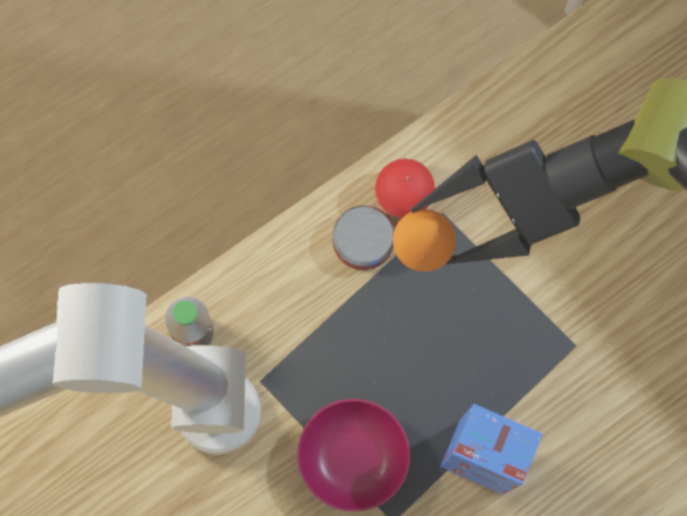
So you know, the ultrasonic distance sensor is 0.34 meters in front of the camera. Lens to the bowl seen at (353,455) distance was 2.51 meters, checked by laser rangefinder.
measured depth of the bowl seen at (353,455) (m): 2.51
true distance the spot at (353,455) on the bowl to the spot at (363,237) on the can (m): 0.41
